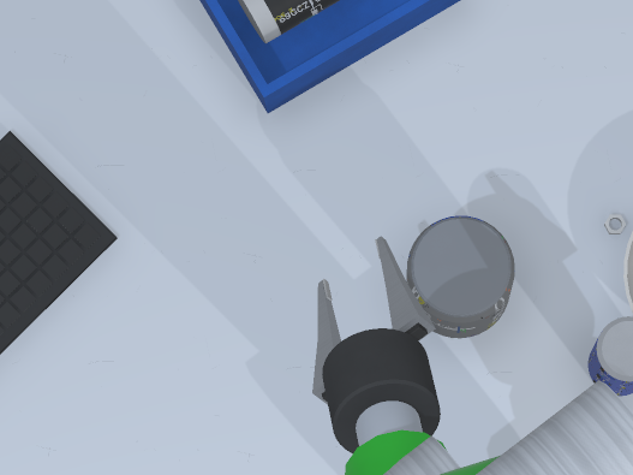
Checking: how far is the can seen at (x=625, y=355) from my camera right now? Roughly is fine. Estimated at 2.6 metres.
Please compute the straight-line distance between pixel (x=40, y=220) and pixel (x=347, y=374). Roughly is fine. Approximately 0.5 metres.
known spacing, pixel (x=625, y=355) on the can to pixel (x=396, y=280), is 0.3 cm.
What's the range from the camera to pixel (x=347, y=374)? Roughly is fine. It's 2.3 metres away.
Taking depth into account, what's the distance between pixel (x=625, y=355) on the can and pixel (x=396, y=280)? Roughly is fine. Roughly 0.3 metres. The 0.3 cm figure must have the wrong number or unit.
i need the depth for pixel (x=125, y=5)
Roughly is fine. About 2.8 metres.
